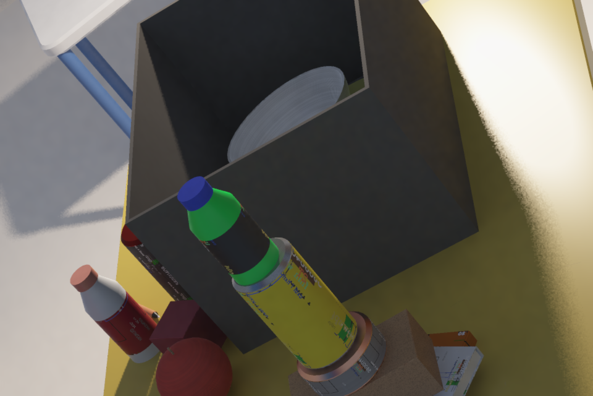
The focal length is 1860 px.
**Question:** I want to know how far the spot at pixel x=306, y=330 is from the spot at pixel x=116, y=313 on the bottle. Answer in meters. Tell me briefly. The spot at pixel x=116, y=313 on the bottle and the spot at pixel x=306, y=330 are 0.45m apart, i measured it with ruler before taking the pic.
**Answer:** That's given as 0.45m.

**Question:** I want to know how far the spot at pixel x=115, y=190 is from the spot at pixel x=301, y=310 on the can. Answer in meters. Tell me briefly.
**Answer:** Straight line: 2.29m.

